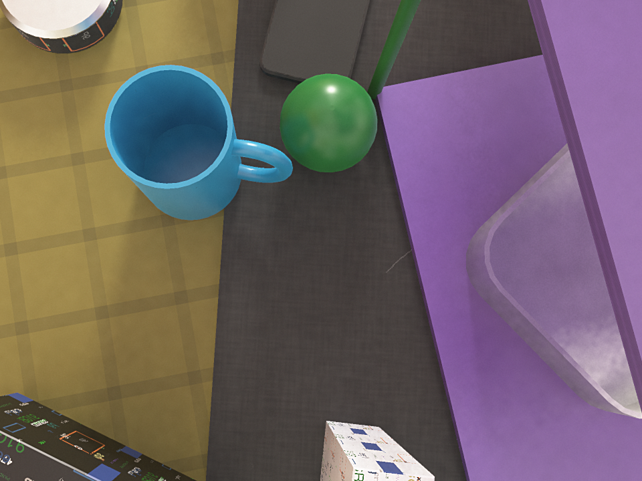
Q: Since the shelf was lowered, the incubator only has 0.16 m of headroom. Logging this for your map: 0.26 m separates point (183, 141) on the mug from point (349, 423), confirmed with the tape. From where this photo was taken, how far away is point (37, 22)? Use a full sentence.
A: The z-distance from the camera to point (37, 22) is 0.53 m.
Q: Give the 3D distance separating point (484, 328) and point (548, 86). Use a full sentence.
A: As the crow flies, point (484, 328) to point (548, 86) is 0.21 m.
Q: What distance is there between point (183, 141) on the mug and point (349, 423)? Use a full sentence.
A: The distance from point (183, 141) on the mug to point (349, 423) is 0.26 m.
